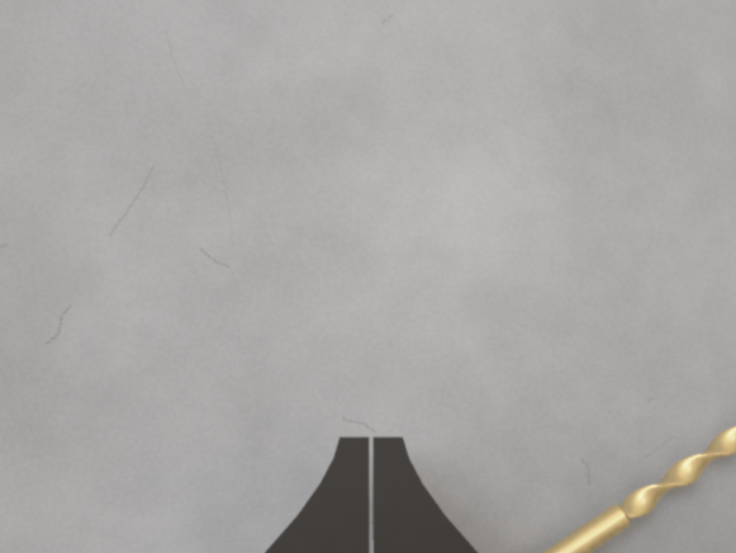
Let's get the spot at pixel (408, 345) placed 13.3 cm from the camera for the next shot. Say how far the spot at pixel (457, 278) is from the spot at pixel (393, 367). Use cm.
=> 2.6 cm
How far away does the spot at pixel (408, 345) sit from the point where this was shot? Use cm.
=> 13 cm
